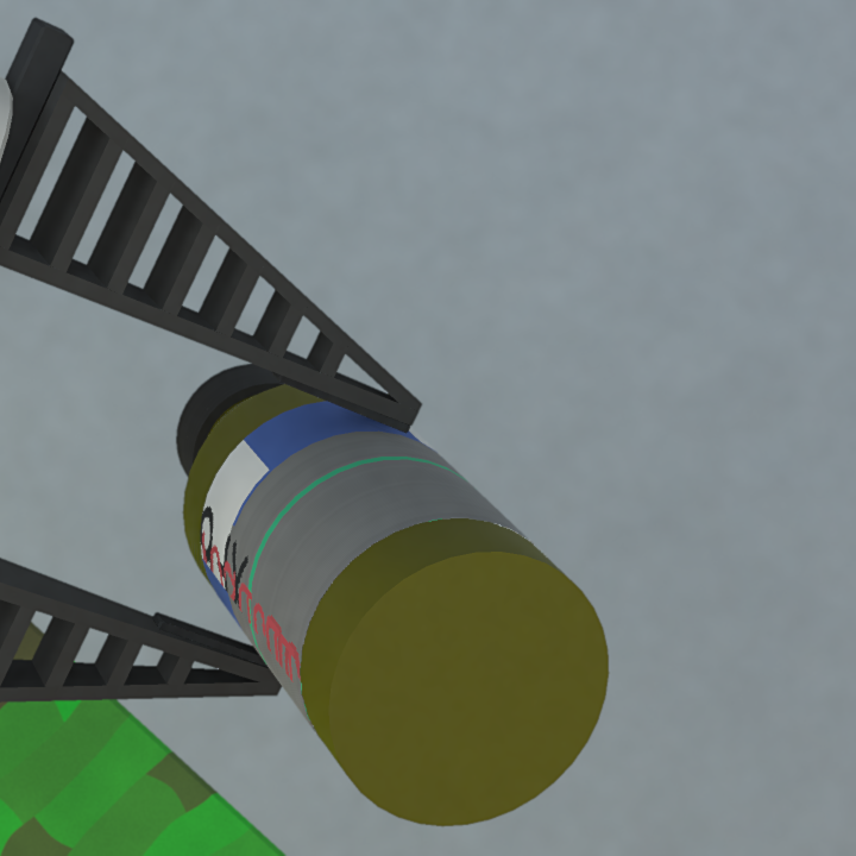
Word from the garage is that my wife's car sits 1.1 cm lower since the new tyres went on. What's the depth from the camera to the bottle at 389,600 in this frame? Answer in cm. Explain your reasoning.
Physical size ≈ 4.6 cm
Edge pixels: (279, 681), (474, 487)
Size in the image = √((474 − 279)² + (681 − 487)²) = 275 px
Focal length ≈ 2600 px
Depth = focal length × physical size / size in the image = 2600 × 4.6 / 275 = 43.5 cm
